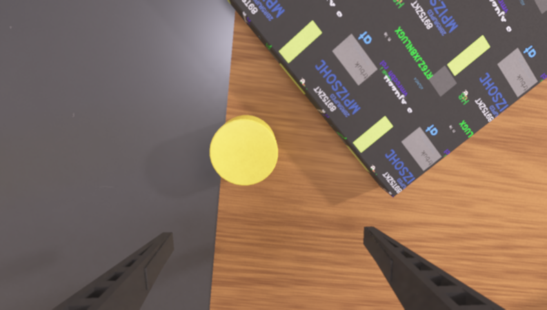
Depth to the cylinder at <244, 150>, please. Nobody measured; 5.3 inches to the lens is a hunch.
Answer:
around 6 inches
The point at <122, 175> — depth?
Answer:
around 7.1 inches
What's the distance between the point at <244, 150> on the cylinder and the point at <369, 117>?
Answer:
around 2.9 inches
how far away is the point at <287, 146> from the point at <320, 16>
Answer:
around 3 inches
